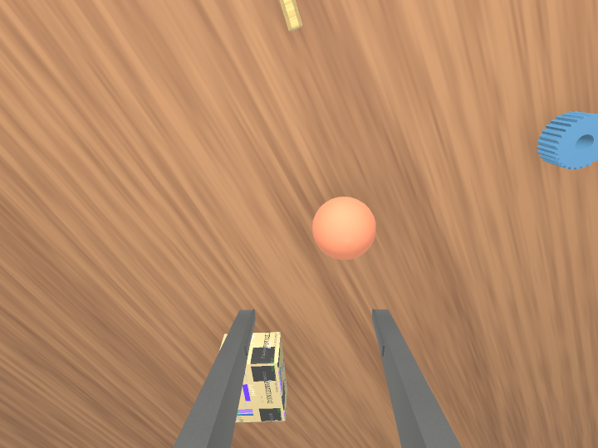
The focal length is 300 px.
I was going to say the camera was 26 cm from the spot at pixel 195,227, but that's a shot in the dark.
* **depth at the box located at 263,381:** 25 cm
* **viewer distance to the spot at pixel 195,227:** 23 cm
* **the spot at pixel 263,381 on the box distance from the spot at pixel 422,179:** 21 cm
